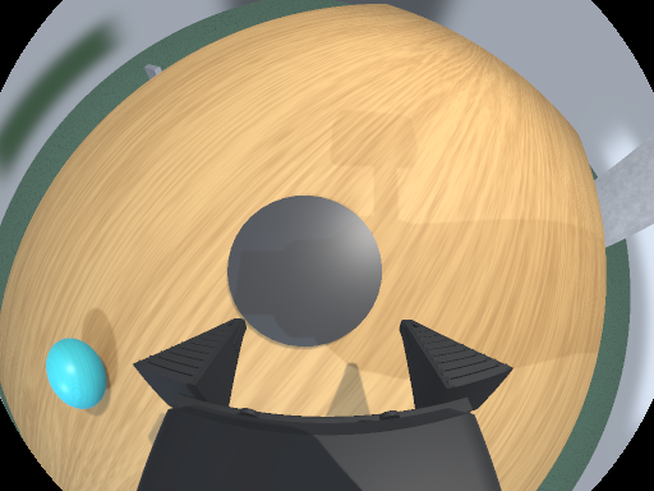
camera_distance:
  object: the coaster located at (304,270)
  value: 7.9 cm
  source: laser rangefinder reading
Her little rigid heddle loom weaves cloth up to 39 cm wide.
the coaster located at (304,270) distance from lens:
7.9 cm.
